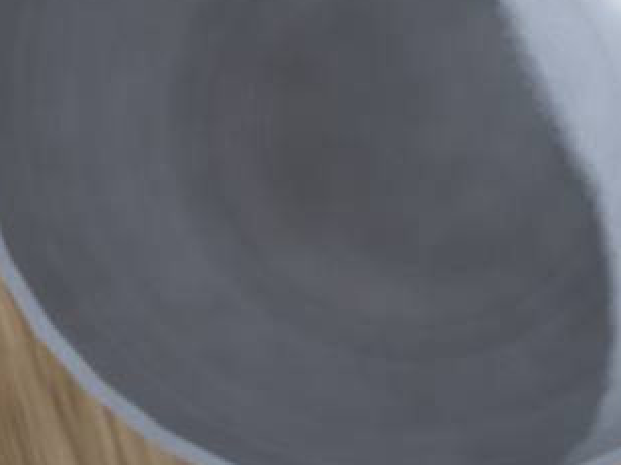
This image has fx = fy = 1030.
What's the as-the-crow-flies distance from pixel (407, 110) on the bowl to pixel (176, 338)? about 75 millimetres
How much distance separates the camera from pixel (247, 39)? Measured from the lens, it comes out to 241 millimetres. 241 millimetres
